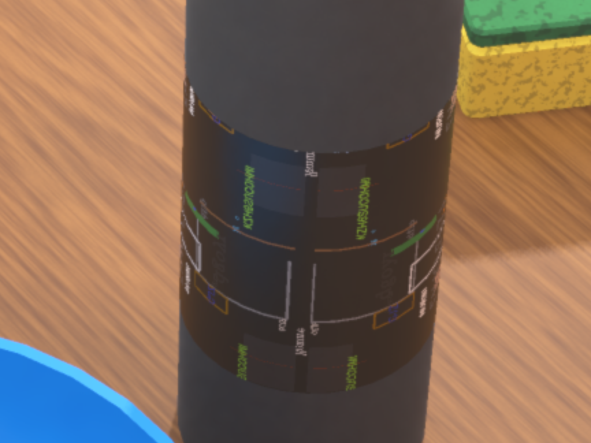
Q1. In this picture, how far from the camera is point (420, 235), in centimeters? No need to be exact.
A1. 79

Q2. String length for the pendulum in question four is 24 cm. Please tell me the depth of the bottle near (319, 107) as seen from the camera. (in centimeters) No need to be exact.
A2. 75

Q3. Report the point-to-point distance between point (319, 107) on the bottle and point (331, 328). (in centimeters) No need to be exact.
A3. 7

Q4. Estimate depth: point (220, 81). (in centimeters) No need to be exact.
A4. 76

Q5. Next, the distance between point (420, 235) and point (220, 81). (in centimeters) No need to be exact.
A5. 6

